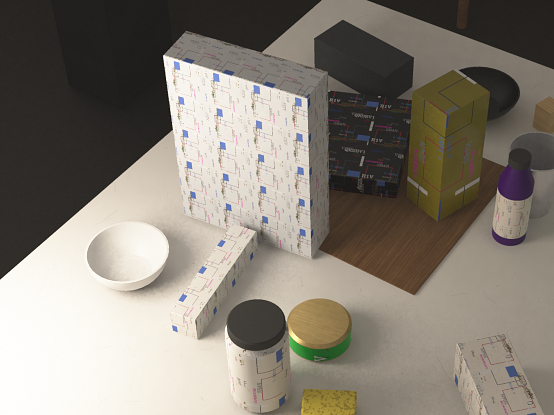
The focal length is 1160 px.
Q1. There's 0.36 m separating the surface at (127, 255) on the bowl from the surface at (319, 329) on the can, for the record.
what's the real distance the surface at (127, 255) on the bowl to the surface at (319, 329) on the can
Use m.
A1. 0.36

